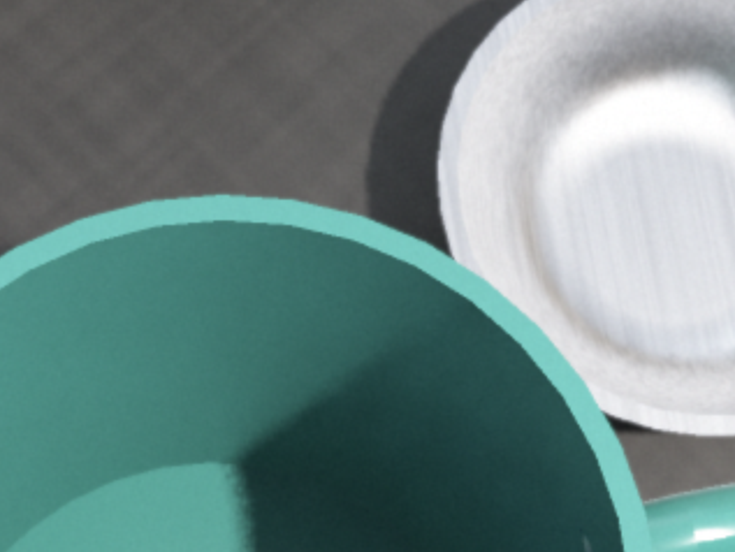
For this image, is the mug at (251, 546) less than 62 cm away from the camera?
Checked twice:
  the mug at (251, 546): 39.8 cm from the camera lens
Yes.
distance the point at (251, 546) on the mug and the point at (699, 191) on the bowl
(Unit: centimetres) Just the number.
11.3
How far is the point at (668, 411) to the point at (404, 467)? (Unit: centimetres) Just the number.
5.1
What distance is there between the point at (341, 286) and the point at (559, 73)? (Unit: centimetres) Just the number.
13
